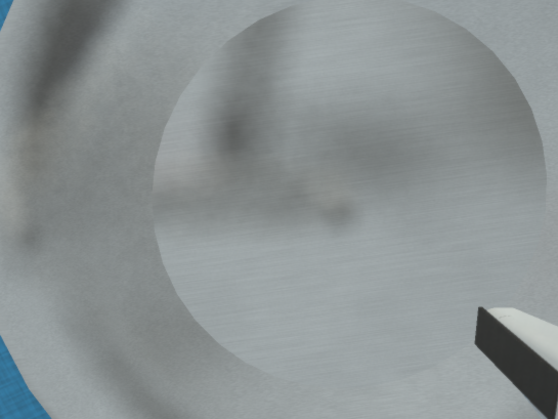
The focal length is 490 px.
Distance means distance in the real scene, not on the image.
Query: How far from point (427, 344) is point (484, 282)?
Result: 3 cm
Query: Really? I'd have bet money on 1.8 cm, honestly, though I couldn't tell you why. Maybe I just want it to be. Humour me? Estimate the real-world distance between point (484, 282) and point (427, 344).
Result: 3 cm
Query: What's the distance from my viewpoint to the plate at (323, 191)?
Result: 16.7 cm
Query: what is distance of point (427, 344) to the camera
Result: 18 cm
